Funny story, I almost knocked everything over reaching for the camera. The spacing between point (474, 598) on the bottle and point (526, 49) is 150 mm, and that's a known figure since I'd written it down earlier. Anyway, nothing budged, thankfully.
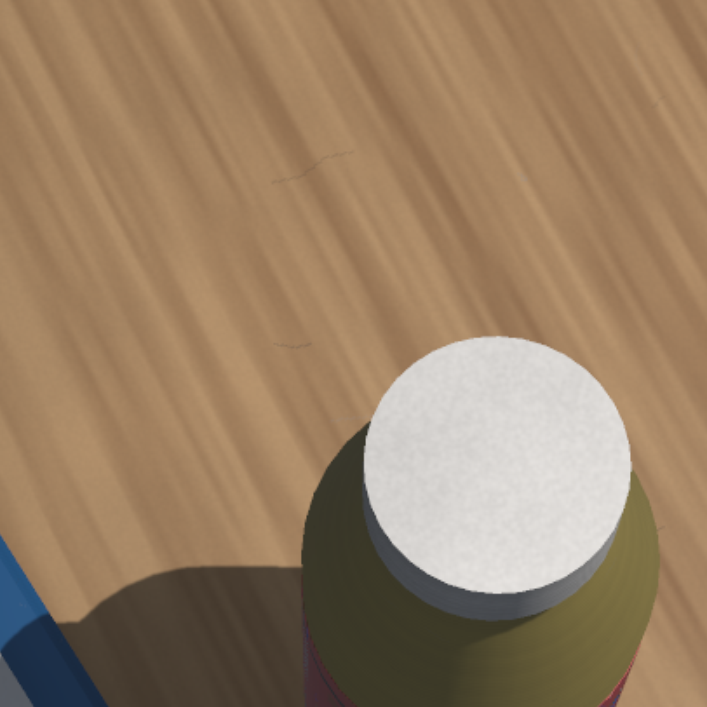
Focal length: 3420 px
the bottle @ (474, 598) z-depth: 314 mm
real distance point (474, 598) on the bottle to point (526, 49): 150 mm
